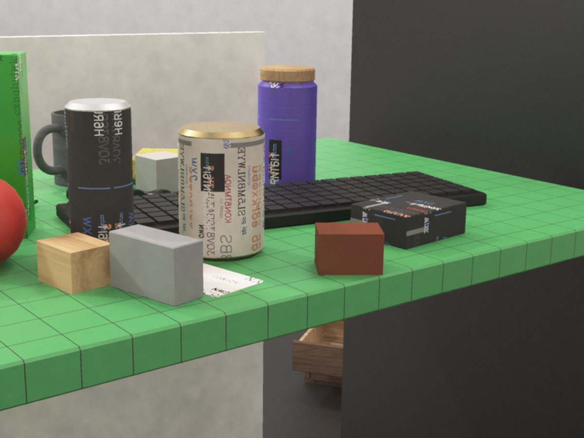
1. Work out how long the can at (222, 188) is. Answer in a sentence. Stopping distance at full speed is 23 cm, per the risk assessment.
Along its longest axis, the can at (222, 188) measures 12.1 cm.
